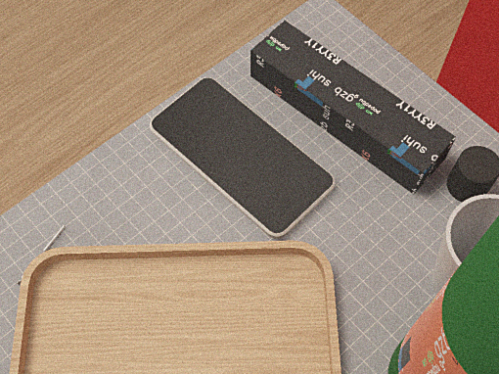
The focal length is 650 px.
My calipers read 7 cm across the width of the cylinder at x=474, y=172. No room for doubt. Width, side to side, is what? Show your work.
Actual span ≈ 7.0 cm (from the question)
There's nothing to calculate: the width is 7.0 cm.
